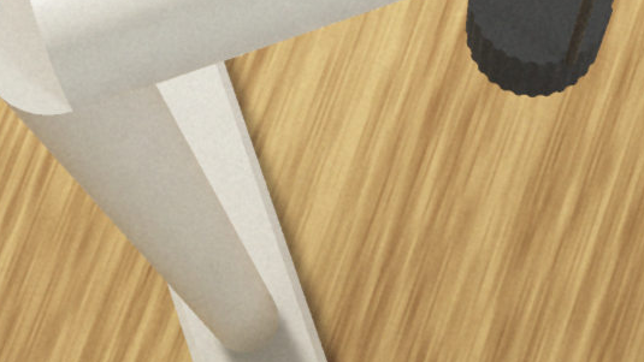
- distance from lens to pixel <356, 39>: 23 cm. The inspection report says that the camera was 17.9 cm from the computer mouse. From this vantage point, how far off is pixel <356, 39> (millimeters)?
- 230 mm
